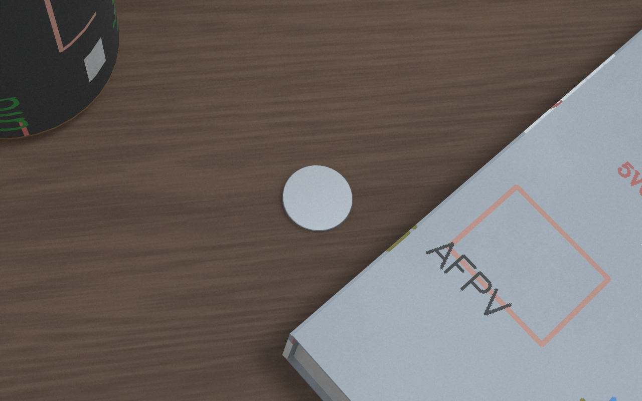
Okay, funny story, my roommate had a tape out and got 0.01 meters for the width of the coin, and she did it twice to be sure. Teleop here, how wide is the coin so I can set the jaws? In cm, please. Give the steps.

Actual size = 1.0 cm (given)
So the width is 1.0 cm.
